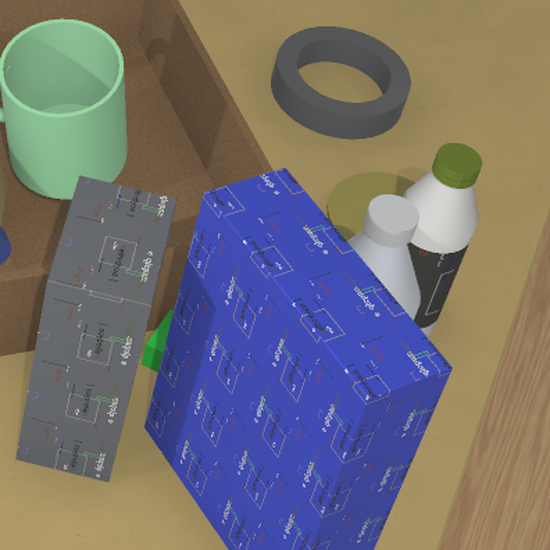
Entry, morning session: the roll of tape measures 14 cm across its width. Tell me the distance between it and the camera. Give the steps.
True span = 14.0 cm (given)
Edges: (275, 61), (404, 104)
Apparent span = √((404 − 275)² + (104 − 61)²) = 136 px
Focal length ≈ 1840 px
Depth = focal length × true span / apparent span = 1840 × 14.0 / 136 = 189.4 cm
